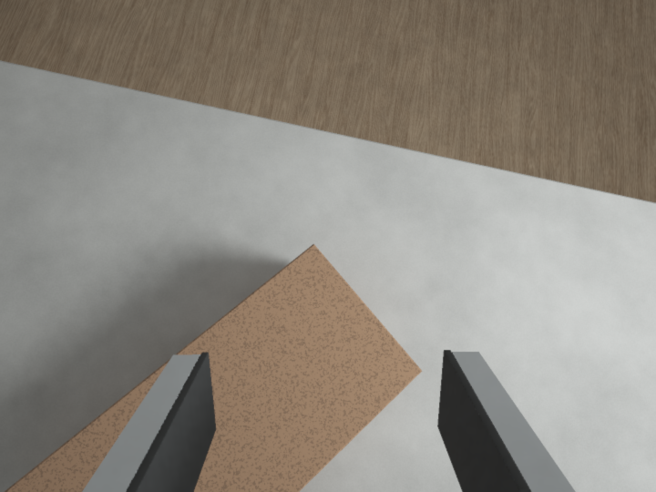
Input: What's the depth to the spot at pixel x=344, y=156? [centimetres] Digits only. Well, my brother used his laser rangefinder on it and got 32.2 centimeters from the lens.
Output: 32.2
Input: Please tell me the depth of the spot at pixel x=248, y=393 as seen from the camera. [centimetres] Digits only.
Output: 21.1
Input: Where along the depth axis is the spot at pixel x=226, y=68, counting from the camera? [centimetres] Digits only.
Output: 140.2
